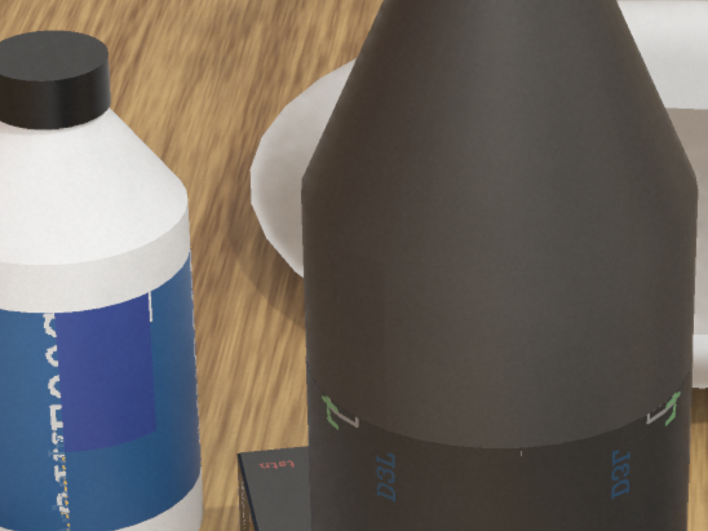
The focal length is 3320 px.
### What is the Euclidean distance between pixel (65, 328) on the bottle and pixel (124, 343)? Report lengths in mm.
16

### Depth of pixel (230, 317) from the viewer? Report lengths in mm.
976

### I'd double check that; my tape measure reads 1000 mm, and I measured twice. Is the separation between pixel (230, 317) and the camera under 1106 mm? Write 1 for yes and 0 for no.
1

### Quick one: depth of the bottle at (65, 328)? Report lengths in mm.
837

